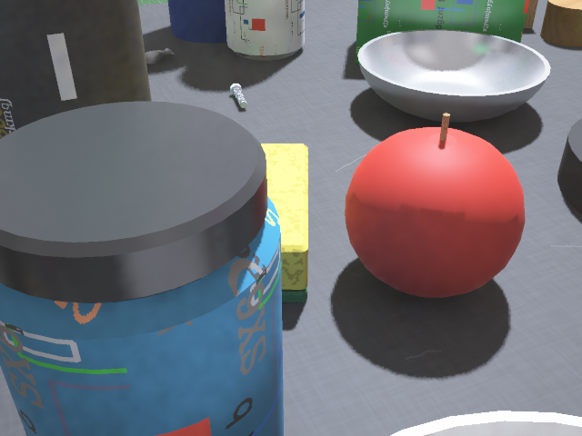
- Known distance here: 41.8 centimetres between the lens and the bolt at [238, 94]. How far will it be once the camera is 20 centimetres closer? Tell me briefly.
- It works out to 21.8 centimetres.
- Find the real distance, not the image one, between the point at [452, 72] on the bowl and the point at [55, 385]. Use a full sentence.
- A straight line from the point at [452, 72] on the bowl to the point at [55, 385] would be 38 centimetres long.
